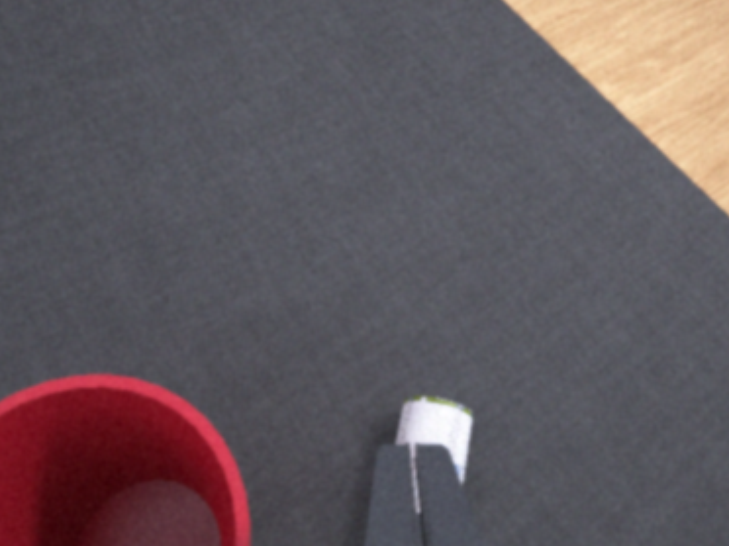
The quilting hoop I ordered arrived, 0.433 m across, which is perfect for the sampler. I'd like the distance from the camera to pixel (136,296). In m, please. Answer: 0.252 m
